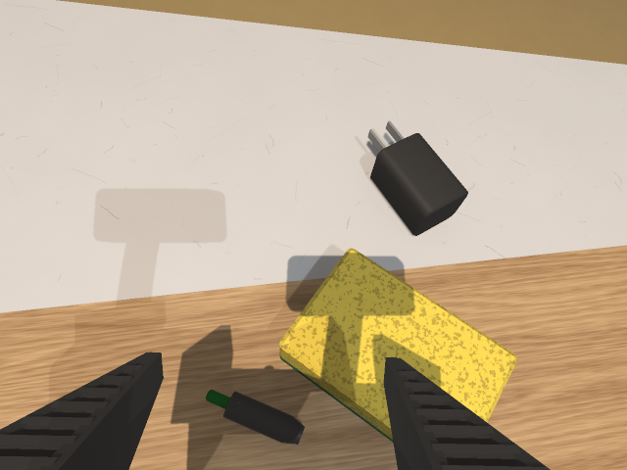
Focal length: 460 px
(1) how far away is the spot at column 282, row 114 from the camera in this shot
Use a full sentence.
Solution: Seen from the camera, the spot at column 282, row 114 lies at a depth of 29.1 cm.
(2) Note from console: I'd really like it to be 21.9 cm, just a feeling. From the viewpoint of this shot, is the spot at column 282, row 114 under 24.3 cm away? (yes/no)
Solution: no
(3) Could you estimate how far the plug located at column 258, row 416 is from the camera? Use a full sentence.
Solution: The plug located at column 258, row 416 has a depth from the camera of 20.3 cm.
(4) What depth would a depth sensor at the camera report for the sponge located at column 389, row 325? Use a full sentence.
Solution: The distance between the lens and the sponge located at column 389, row 325 is 20.6 cm.
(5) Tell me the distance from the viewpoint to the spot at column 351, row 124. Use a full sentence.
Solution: Along the camera's viewing axis, the spot at column 351, row 124 is 29.1 cm out.
